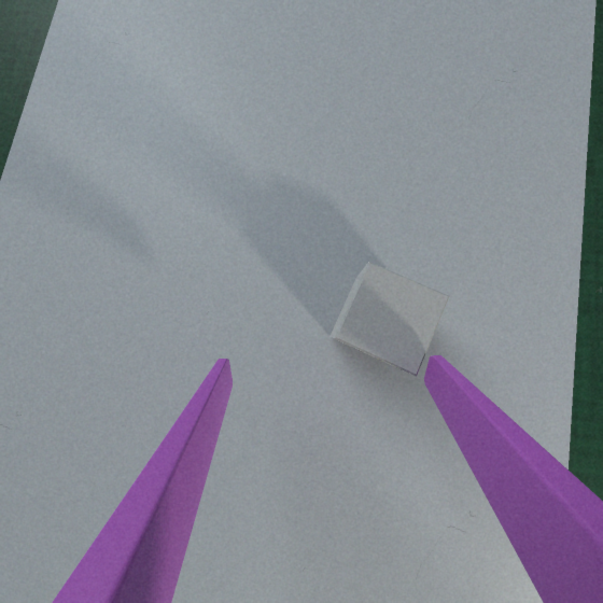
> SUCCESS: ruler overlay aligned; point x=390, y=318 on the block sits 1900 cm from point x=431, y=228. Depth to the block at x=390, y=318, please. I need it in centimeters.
9.6 cm
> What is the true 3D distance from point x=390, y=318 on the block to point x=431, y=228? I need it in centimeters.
That 1900 cm doesn't fit this picture. I'd estimate 6.7 cm.
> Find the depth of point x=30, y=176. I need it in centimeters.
14.9 cm
